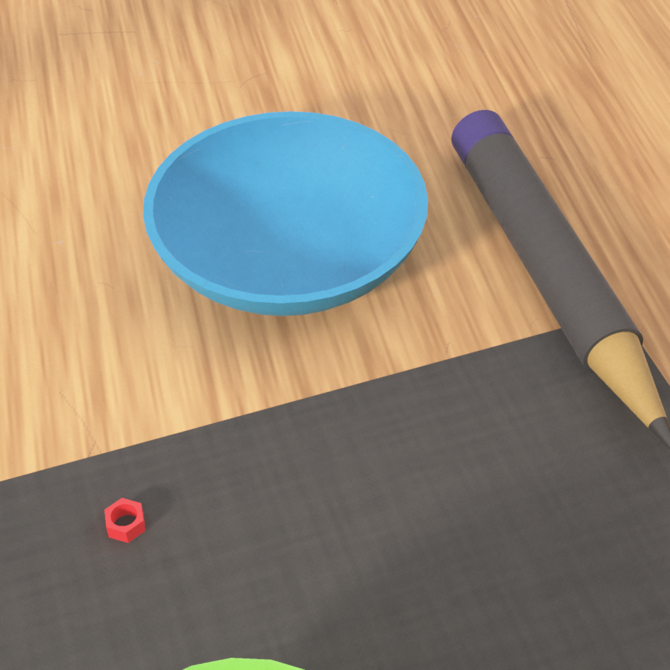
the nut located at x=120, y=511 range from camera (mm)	330
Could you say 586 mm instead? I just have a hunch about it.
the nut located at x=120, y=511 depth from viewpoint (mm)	330
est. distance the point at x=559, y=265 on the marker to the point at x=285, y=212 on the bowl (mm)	93
